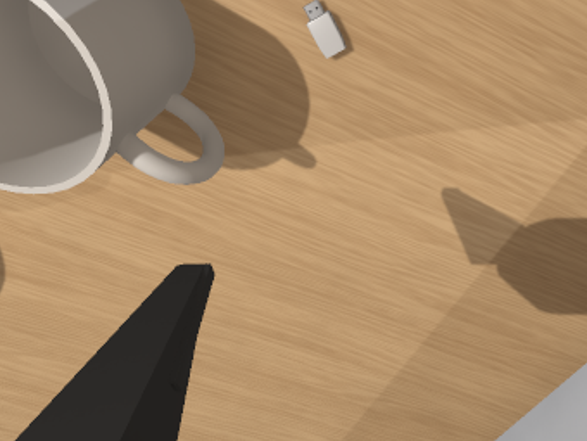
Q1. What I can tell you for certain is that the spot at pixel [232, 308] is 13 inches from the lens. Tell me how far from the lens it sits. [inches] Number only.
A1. 13

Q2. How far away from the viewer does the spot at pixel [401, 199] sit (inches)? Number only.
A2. 10.1

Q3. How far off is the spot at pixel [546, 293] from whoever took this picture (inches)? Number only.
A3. 11.1

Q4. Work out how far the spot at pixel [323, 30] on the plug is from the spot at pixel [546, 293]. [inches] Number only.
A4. 9

